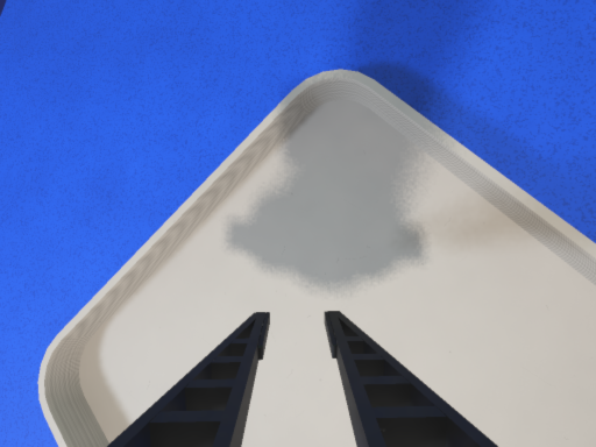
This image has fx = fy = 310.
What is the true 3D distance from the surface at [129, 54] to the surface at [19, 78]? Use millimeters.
Approximately 128 mm.
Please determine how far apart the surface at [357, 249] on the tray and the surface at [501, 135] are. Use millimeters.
roughly 105 mm
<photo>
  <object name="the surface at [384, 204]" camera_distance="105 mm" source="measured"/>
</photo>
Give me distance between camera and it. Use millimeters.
Using the given value, 105 mm.
